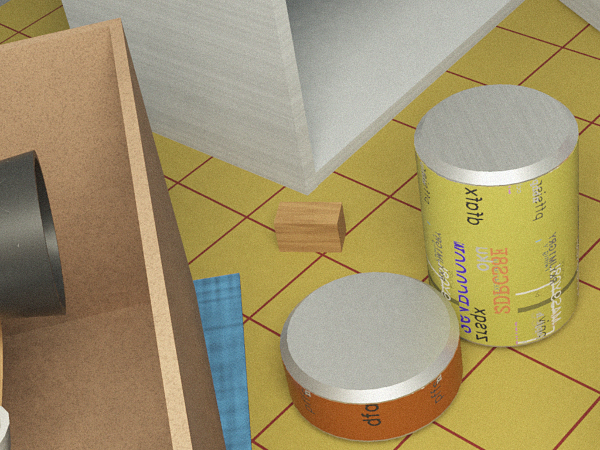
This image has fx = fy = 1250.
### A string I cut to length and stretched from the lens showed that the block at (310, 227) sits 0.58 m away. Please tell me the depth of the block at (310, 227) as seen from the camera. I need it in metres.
0.58

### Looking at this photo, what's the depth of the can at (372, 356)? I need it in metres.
0.493

